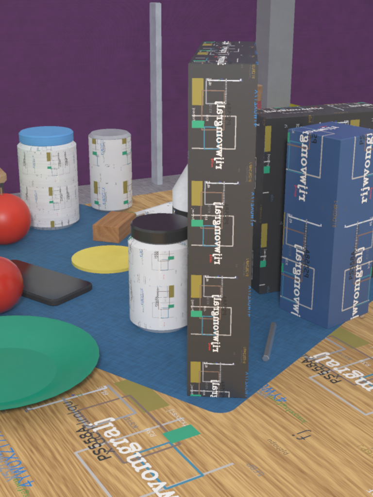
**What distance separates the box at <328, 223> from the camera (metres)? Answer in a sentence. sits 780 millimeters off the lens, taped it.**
You said it's 0.78 metres.

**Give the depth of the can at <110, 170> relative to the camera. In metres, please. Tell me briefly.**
1.172 metres from the camera.

